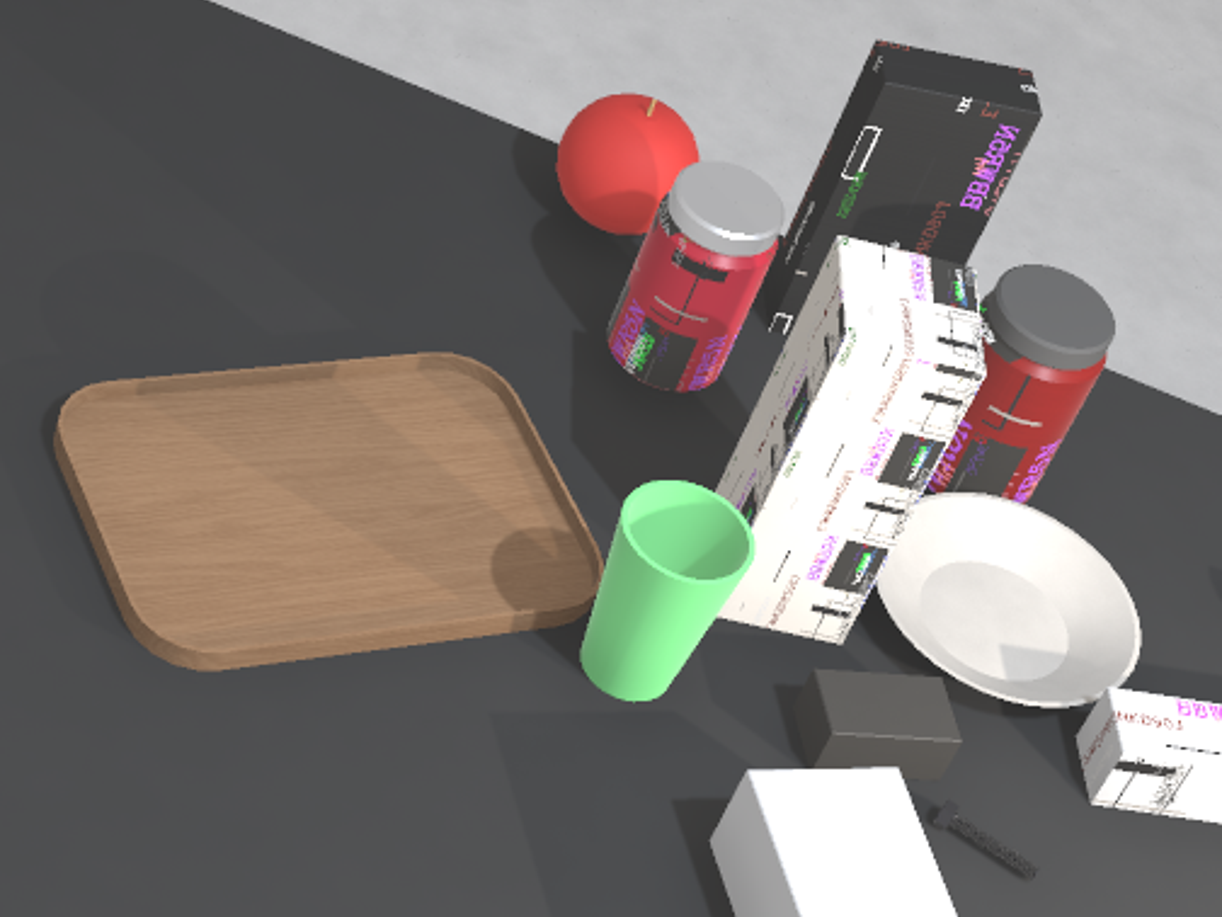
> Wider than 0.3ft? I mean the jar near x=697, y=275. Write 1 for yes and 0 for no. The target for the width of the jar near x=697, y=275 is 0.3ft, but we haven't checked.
0
